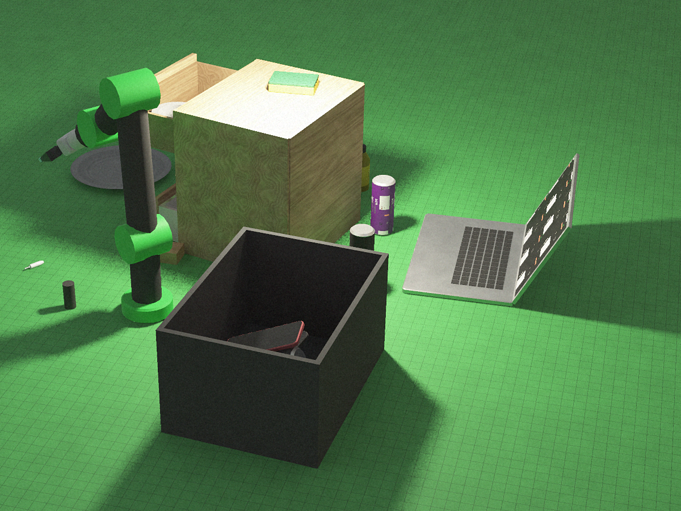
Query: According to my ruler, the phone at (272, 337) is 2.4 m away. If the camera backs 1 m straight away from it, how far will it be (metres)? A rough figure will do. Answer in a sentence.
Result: It works out to 3.4 m.
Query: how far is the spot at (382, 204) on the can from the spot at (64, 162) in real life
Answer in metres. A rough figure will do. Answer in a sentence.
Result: It comes to 0.9 m.
